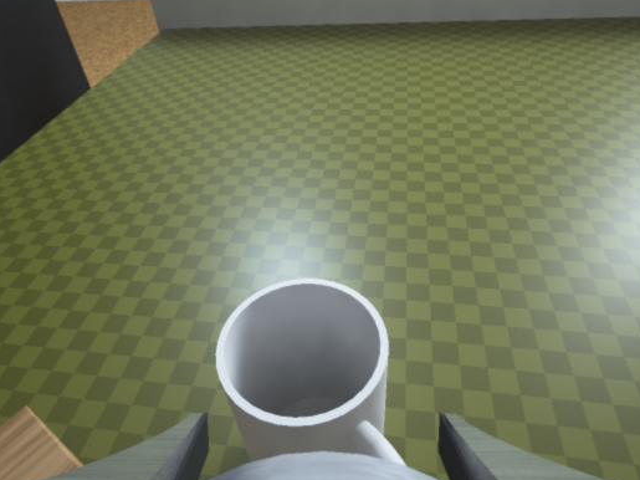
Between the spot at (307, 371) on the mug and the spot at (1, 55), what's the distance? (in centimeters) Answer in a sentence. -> The 3D distance between the spot at (307, 371) on the mug and the spot at (1, 55) comes to 83 cm.
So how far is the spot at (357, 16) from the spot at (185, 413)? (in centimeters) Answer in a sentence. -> Measured in 3D, the distance from the spot at (357, 16) to the spot at (185, 413) is 73.2 cm.
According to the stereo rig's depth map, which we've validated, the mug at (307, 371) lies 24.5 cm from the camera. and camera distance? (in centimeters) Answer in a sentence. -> The mug at (307, 371) has a depth from the camera of 24.5 cm.
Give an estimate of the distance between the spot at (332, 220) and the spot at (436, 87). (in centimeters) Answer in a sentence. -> The 3D distance between the spot at (332, 220) and the spot at (436, 87) comes to 28.2 cm.
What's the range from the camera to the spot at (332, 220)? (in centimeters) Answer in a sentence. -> In camera coordinates, the spot at (332, 220) has a depth of 38.5 cm.
